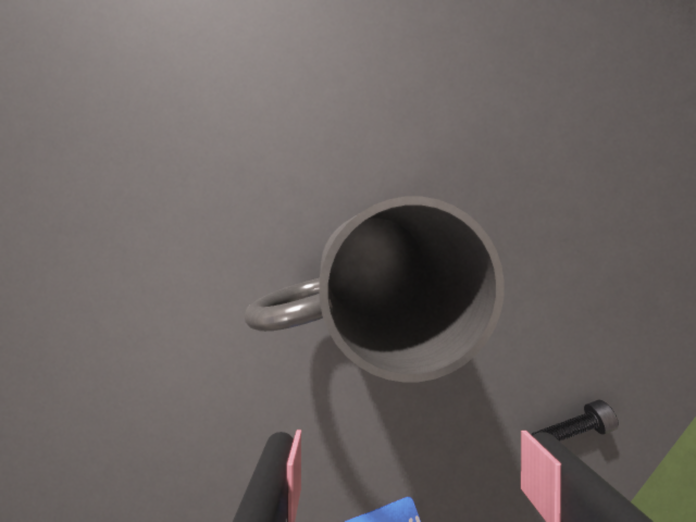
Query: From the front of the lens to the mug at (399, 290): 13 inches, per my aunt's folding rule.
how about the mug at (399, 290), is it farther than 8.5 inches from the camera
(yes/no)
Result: Yes.
